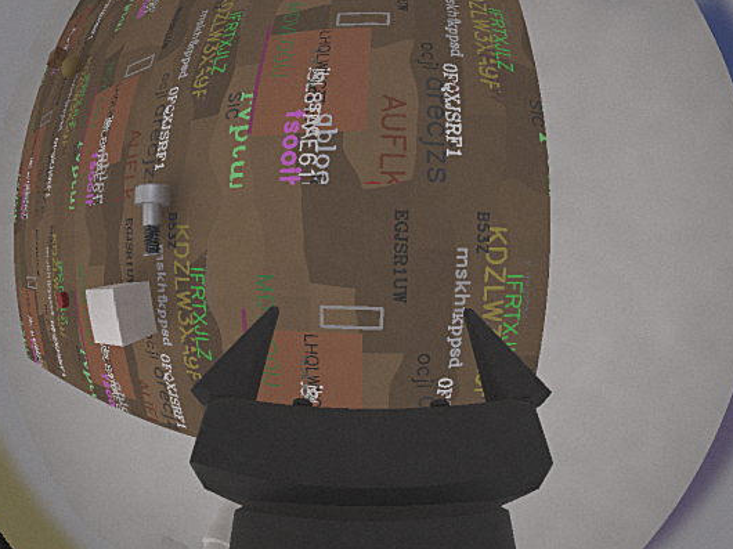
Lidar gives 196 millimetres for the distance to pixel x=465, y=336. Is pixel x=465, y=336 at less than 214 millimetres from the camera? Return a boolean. True
